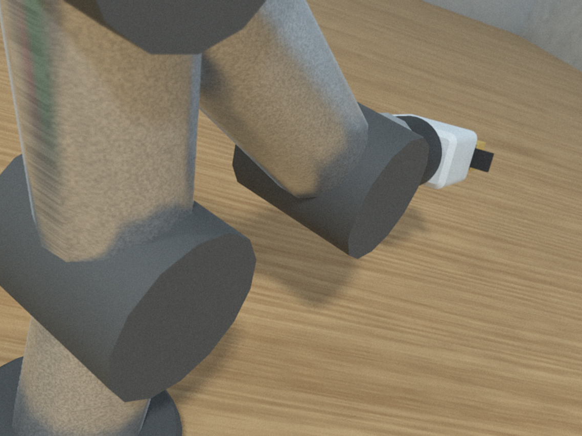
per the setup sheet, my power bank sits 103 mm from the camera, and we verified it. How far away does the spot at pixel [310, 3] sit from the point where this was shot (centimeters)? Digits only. 200.4
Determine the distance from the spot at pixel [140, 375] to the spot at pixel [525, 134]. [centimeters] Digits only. 129.6
